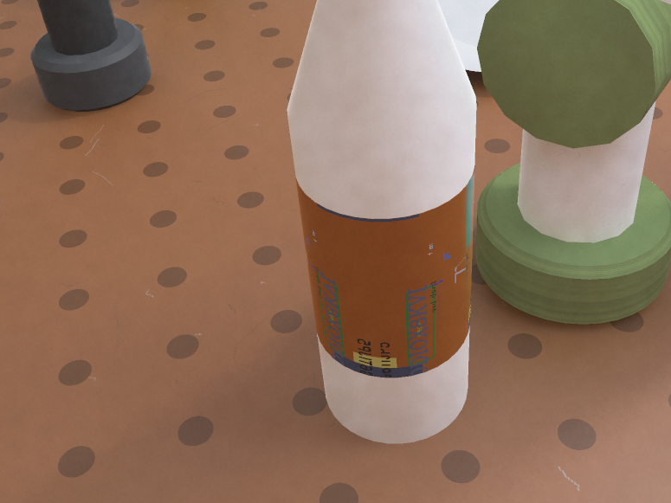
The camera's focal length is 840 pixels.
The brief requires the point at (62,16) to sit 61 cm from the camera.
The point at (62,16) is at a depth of 51.1 cm.
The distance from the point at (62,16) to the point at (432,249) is 34.4 cm.
